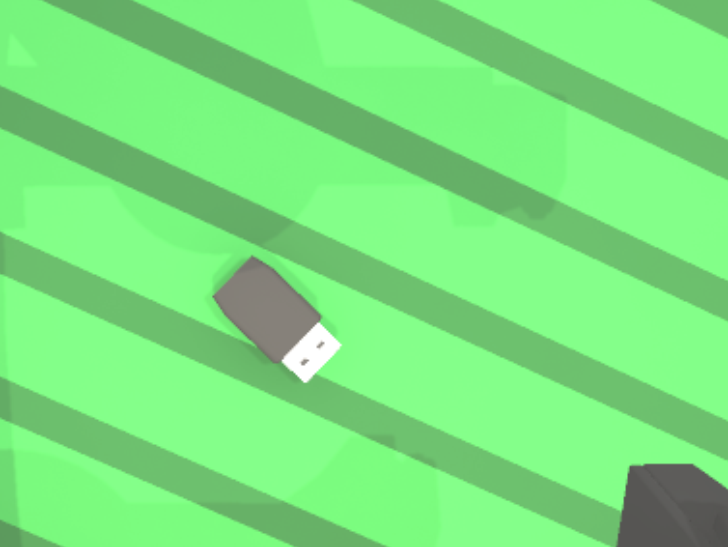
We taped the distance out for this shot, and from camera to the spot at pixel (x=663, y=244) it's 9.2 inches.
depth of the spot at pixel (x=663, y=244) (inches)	9.2
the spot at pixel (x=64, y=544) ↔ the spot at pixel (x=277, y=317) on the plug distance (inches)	3.3
